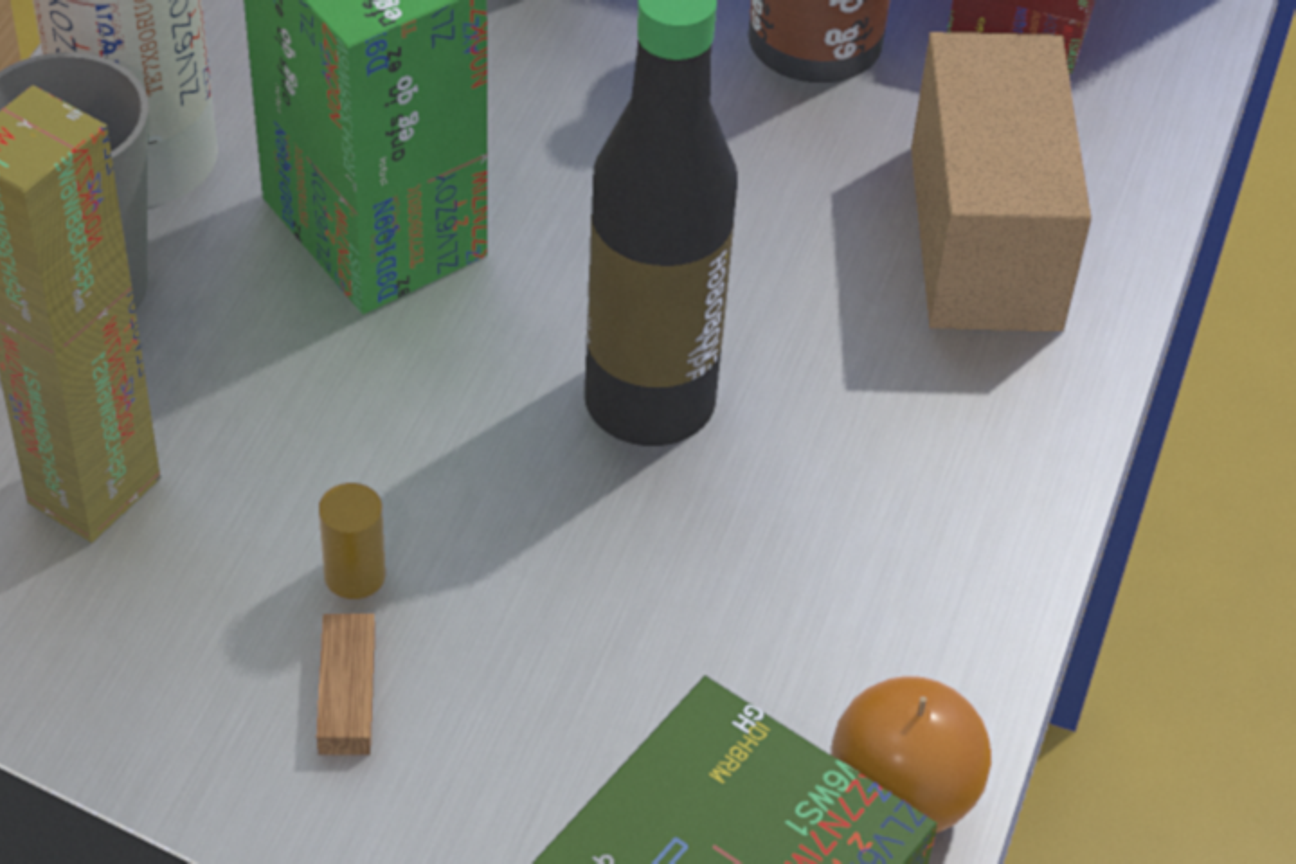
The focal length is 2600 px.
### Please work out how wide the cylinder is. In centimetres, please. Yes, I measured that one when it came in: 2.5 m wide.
2.5 m can't be right. It looks like about 2.5 centimetres.

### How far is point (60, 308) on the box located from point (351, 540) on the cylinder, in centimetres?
15.4 centimetres

